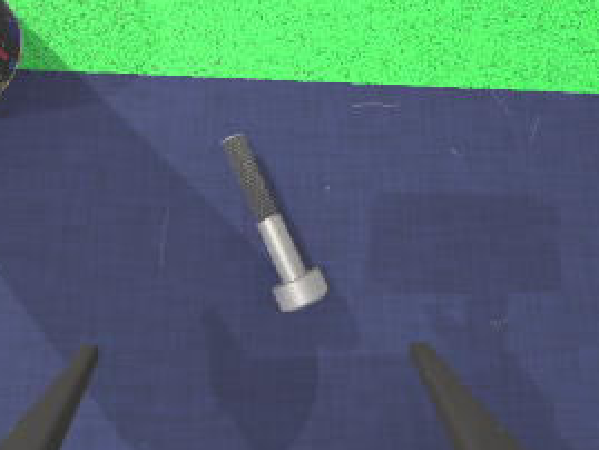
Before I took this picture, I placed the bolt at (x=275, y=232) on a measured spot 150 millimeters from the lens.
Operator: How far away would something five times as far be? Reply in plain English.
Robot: It works out to 750 millimeters.
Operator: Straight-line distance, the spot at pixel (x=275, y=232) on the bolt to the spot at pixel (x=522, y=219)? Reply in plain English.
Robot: The 3D distance between the spot at pixel (x=275, y=232) on the bolt and the spot at pixel (x=522, y=219) comes to 99 millimeters.
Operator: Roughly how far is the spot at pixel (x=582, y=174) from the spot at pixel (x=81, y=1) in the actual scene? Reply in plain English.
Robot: The distance from the spot at pixel (x=582, y=174) to the spot at pixel (x=81, y=1) is 214 millimeters.
